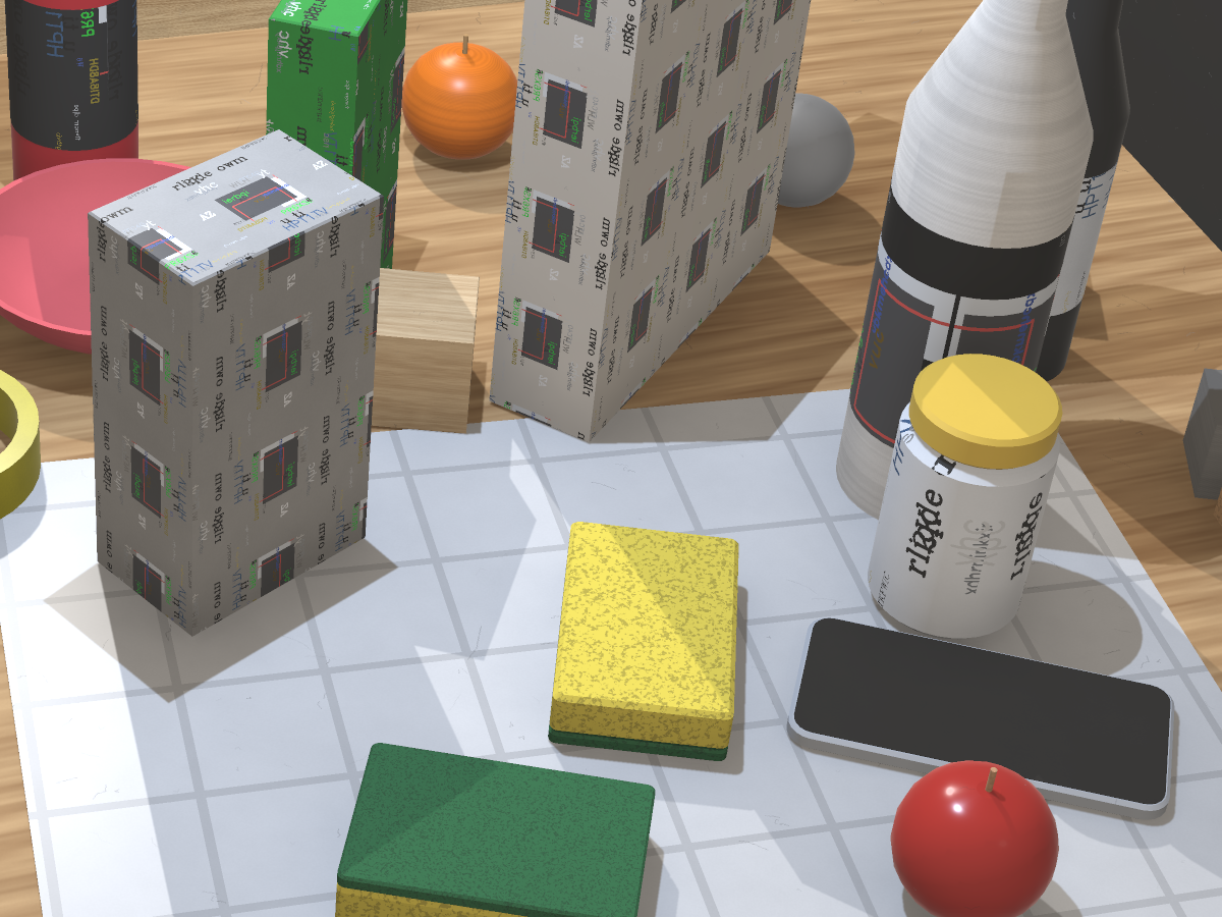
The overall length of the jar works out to 11.8 cm.
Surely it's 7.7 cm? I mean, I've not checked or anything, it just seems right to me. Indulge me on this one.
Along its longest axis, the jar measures 11.8 cm.
